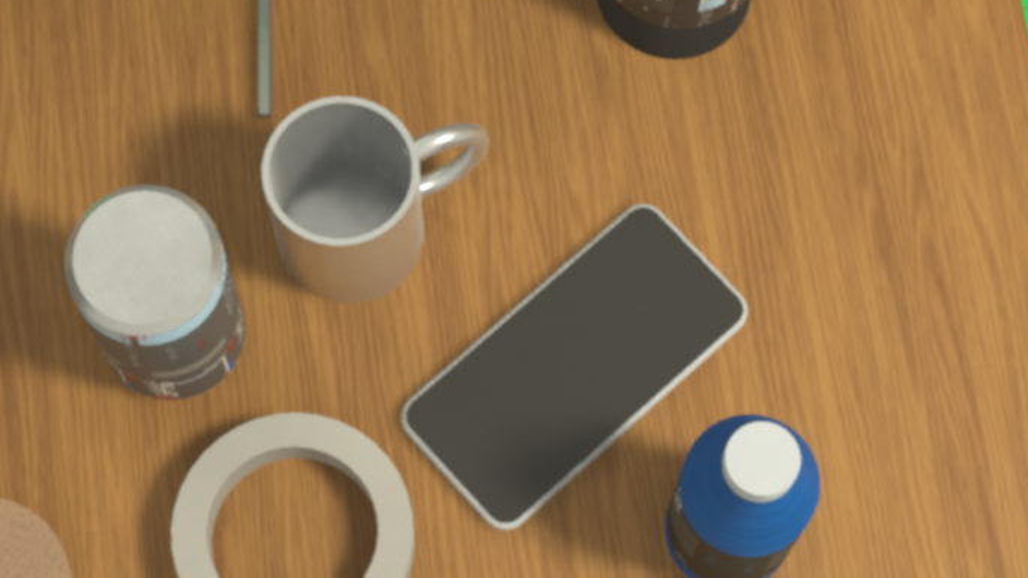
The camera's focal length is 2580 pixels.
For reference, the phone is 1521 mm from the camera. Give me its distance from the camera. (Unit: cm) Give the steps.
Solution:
Depth = 152.1 cm (your figure)
No estimate is needed, so the answer is 152.1 cm.
